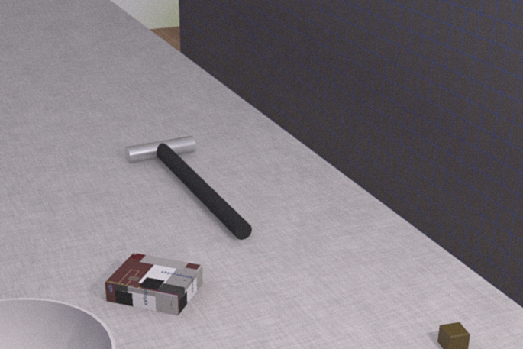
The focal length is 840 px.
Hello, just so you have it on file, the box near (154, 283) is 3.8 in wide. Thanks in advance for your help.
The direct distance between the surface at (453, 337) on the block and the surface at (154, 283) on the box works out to 13.1 in.
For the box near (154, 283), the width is 3.8 in.
